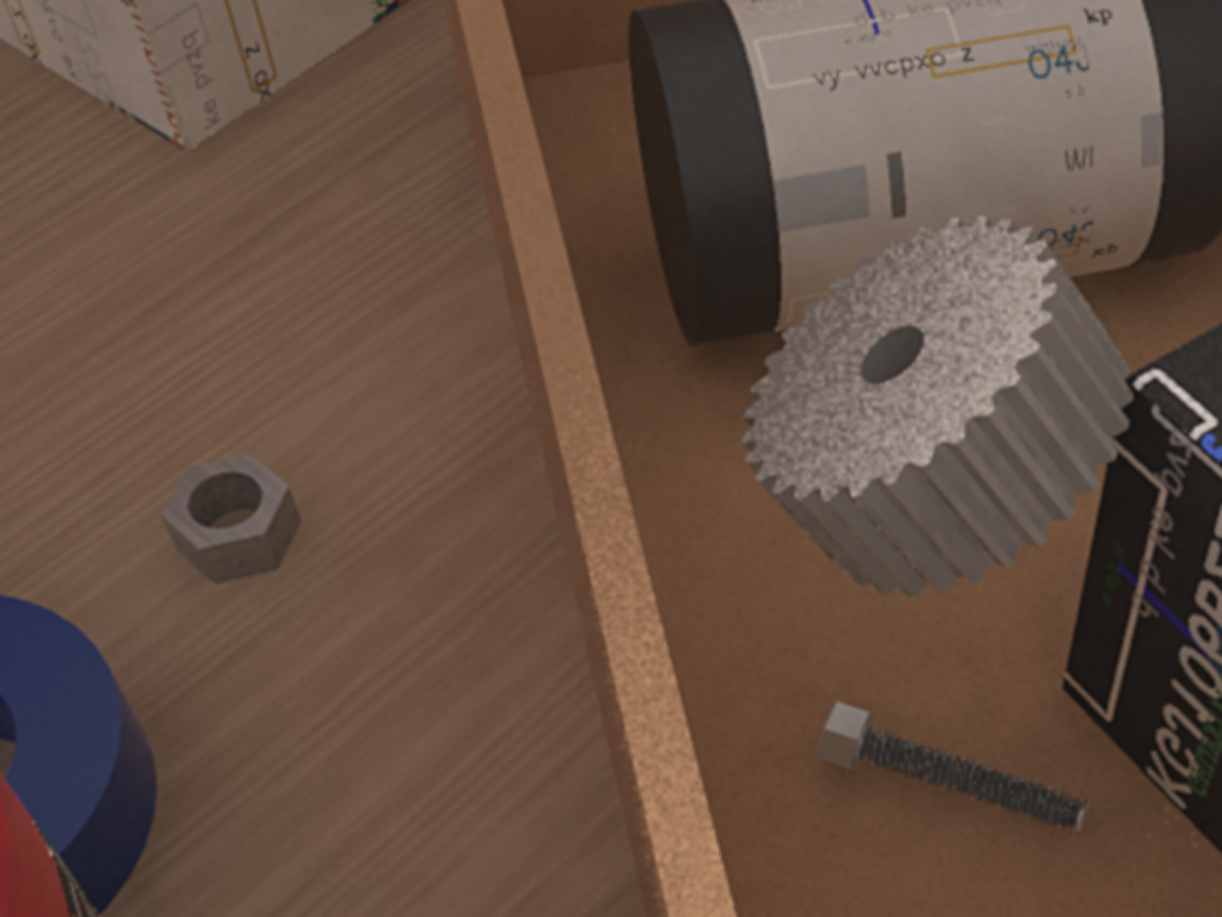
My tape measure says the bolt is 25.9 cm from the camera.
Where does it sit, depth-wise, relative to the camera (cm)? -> 25.9 cm.
